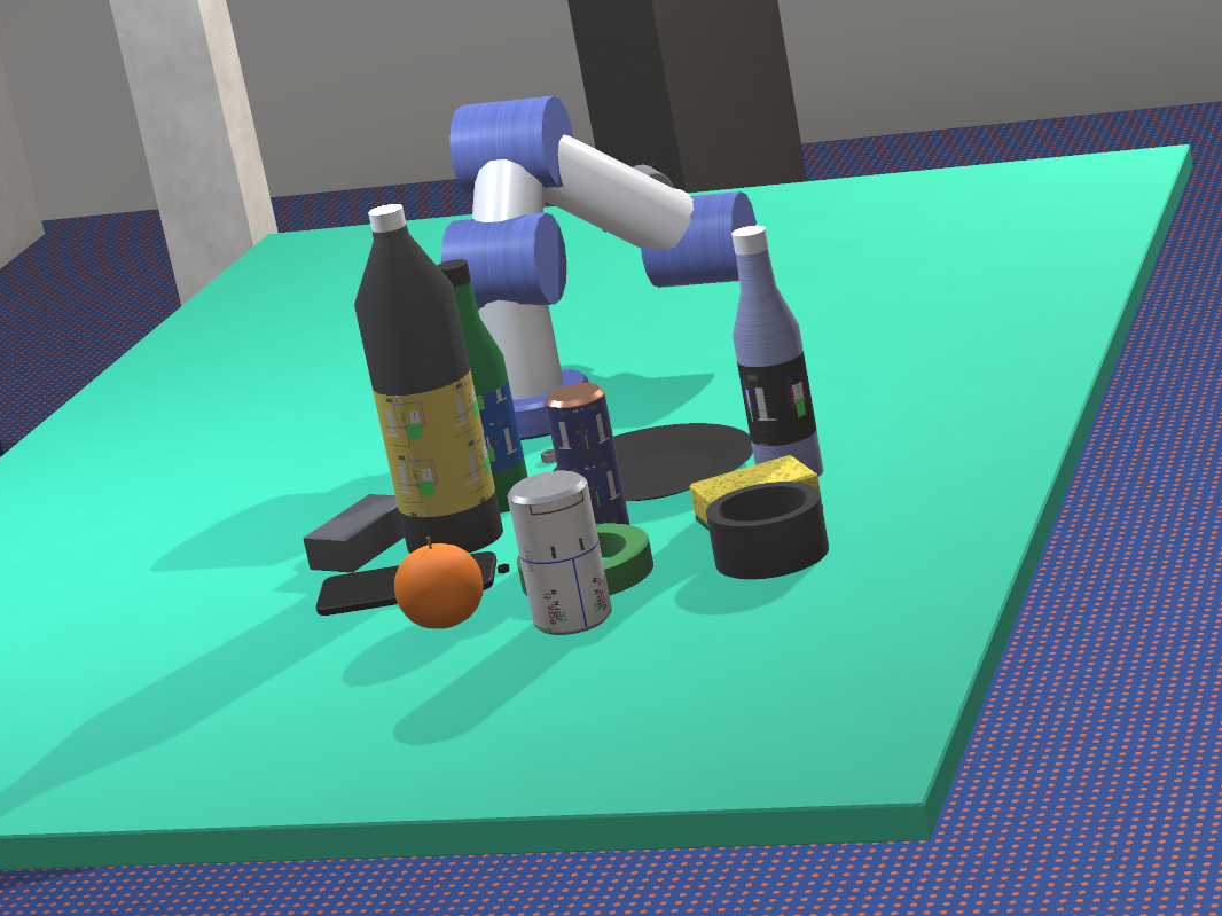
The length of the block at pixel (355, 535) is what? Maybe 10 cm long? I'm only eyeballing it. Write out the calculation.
Depth ≈ 288.6 cm
Endpoints: (310, 567), (398, 508)
Size in pixels = √((398 − 310)² + (567 − 508)²) = 106 px
Focal length ≈ 3220 px
Physical size = depth × size in pixels ÷ focal length = 288.6 × 106 ÷ 3220 = 9.5 cm
